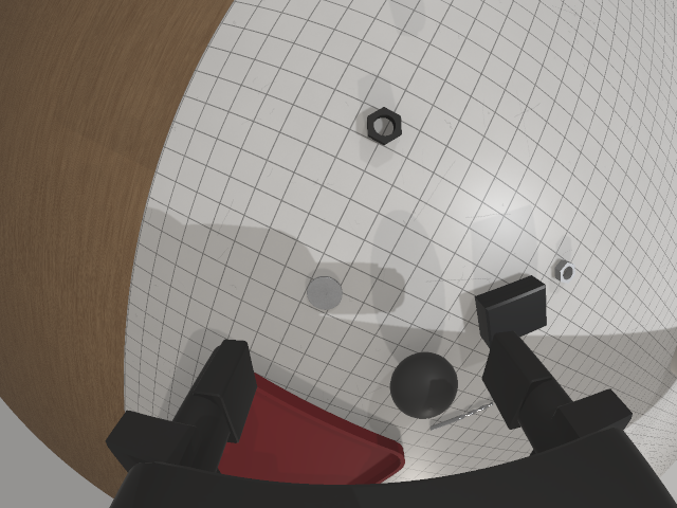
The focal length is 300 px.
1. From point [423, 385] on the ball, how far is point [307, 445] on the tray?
12.1 cm
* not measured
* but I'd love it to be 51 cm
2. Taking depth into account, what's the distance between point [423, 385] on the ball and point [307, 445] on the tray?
12.1 cm
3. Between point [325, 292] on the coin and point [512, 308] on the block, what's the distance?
10.4 cm
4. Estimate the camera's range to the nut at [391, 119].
13.2 cm
